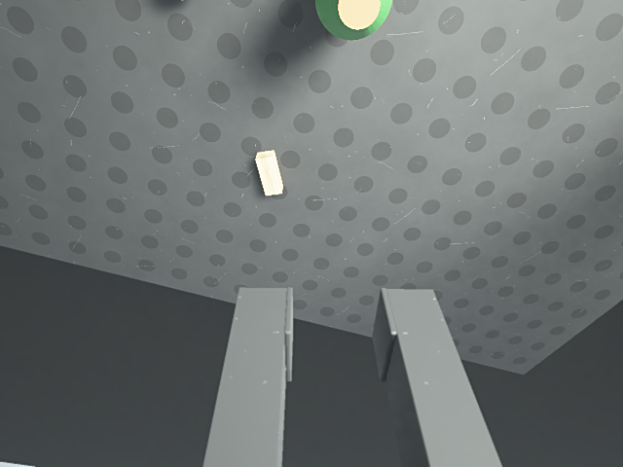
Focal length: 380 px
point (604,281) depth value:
26.3 inches
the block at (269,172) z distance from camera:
20.4 inches
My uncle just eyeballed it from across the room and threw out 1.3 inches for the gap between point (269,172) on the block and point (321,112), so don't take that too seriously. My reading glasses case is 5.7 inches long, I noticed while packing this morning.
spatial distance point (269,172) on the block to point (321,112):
4.2 inches
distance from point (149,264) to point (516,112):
23.7 inches
